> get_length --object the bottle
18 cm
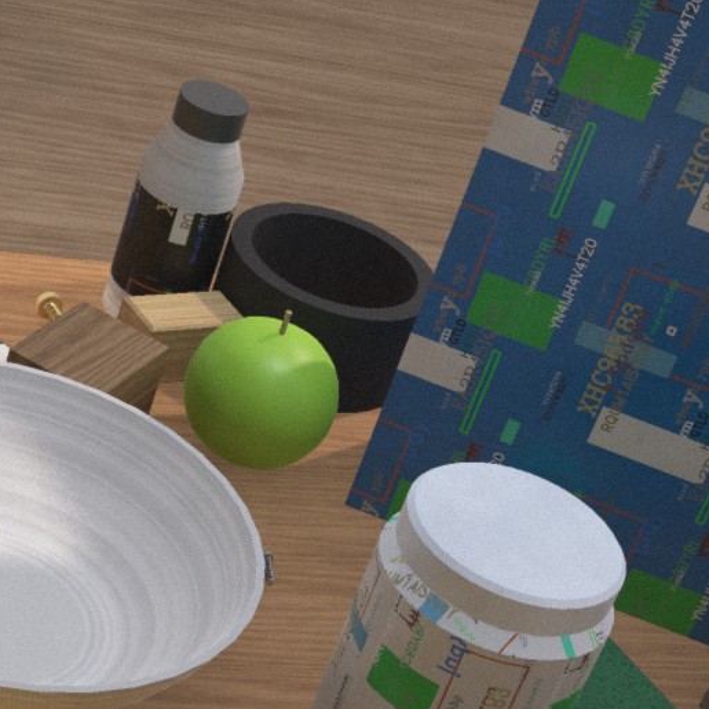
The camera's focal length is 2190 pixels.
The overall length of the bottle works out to 18 cm.
